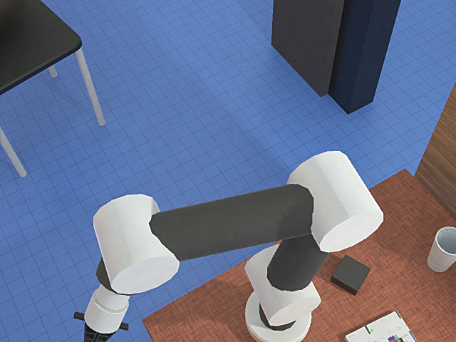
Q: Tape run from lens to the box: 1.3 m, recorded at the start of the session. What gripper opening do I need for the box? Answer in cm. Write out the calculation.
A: Depth = 130.0 cm (from the question)
Edges: (337, 267), (362, 282)
Size in the image = √((362 - 337)² + (282 - 267)²) = 29 px
Focal length ≈ 570 px
Physical size = depth × size in the image / focal length = 130.0 × 29 / 570 = 6.6 cm
